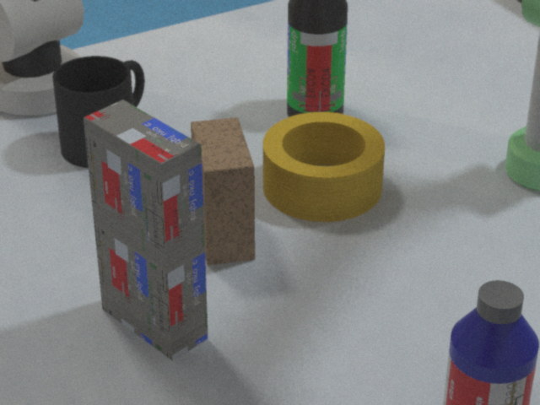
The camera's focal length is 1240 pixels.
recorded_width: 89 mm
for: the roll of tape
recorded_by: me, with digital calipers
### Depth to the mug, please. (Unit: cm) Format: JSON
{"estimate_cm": 93.3}

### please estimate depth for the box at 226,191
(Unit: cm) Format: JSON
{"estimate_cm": 83.3}

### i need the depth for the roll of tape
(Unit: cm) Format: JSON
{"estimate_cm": 88.9}

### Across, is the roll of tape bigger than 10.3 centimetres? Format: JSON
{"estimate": false}

